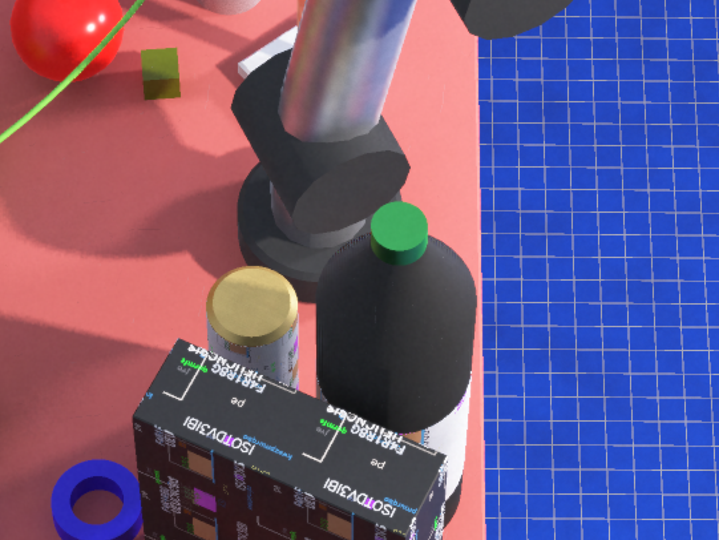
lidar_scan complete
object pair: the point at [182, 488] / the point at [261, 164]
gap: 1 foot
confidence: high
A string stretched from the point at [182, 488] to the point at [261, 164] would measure 1 foot.
